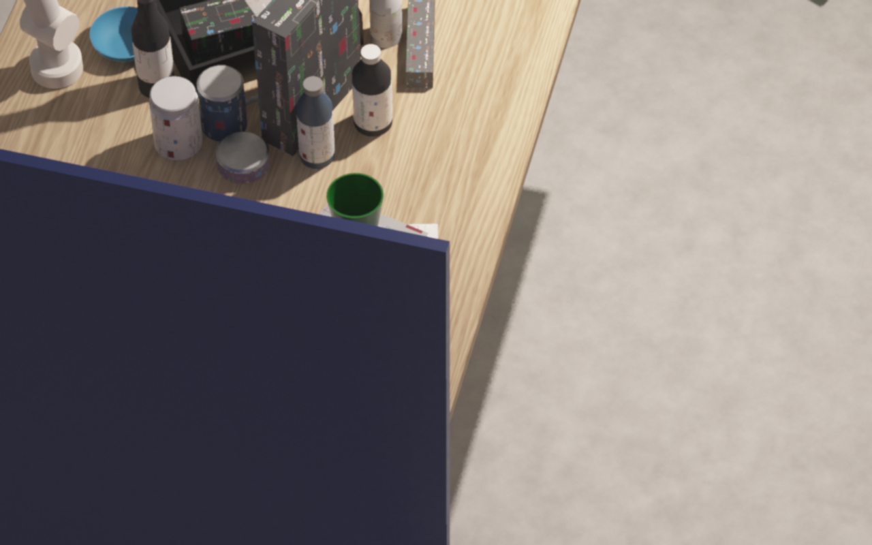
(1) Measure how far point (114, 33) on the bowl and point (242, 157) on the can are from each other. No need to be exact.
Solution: Around 37cm.
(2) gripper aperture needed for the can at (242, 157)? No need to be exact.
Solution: Around 8cm.
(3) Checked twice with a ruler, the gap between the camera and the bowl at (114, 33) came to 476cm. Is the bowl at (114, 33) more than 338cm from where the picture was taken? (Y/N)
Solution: Y.
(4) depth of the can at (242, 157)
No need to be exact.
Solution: Around 456cm.
